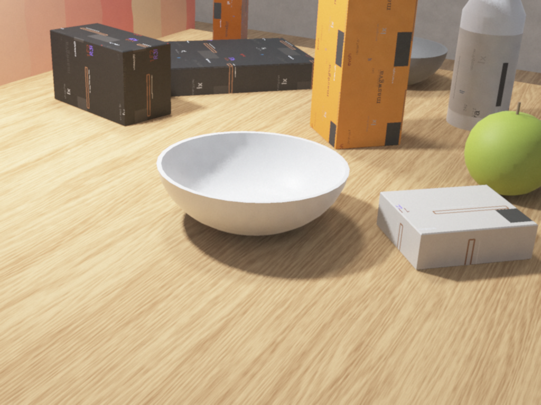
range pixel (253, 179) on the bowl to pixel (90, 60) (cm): 25
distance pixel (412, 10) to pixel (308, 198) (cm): 26
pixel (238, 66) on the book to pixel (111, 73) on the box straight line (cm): 17
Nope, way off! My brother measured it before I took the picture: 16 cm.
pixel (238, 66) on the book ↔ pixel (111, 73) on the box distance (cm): 16
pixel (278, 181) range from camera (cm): 58
